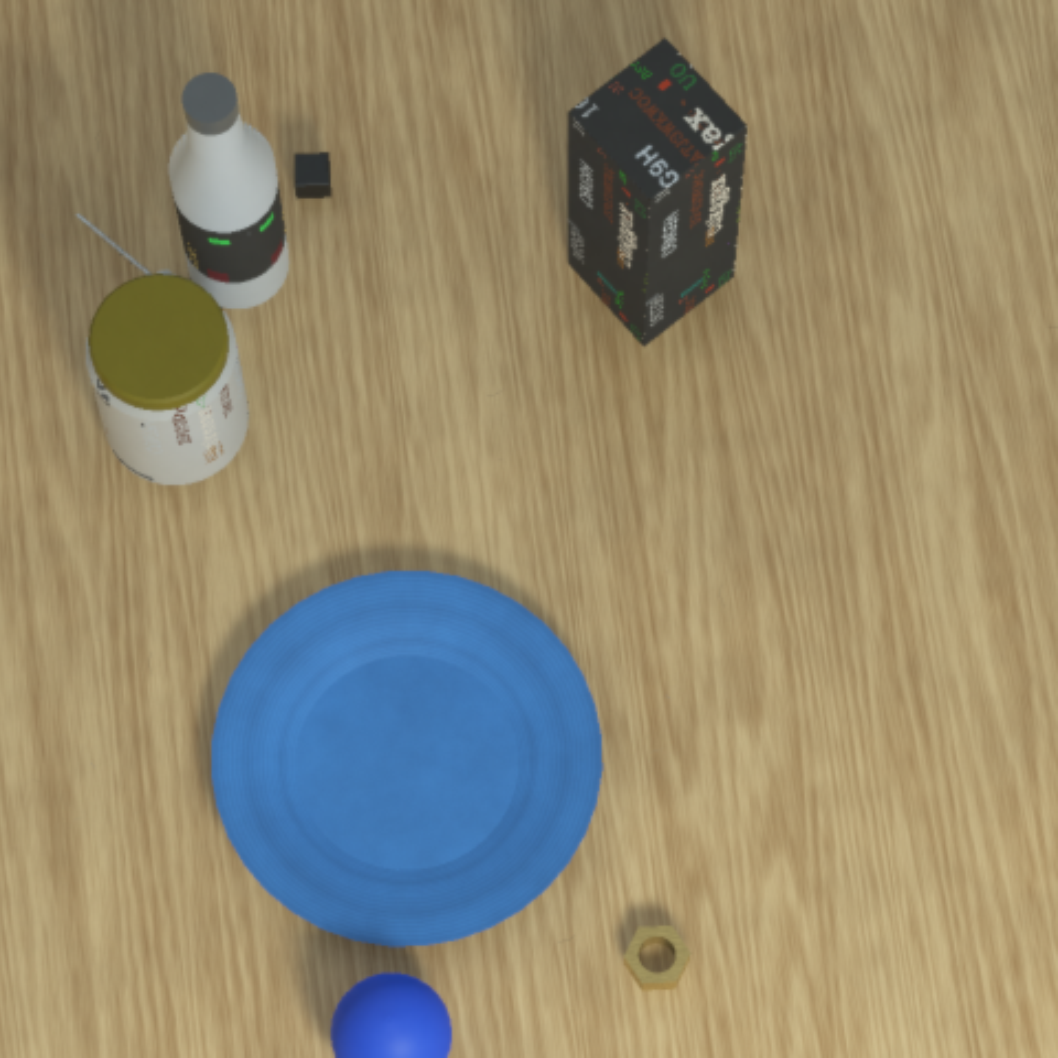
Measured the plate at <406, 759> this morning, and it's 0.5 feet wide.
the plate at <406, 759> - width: 0.5 feet
